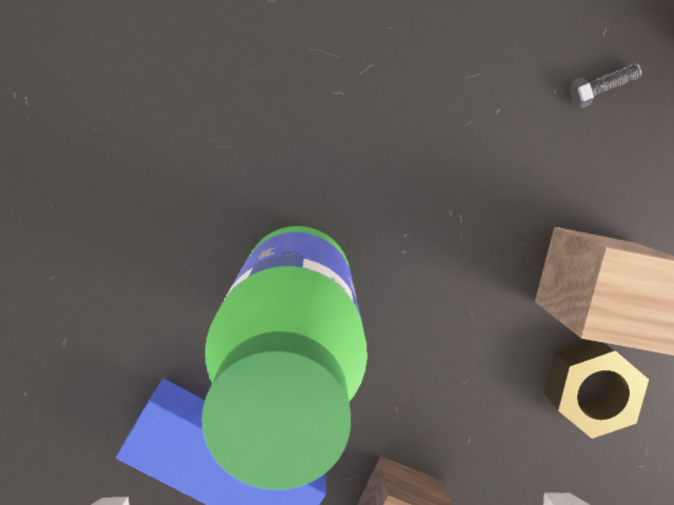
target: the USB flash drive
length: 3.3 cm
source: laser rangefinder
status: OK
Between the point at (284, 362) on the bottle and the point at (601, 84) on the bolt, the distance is 17.7 cm.
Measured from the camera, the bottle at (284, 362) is 12.6 cm away.
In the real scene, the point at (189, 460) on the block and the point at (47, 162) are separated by 12.6 cm, point to point.
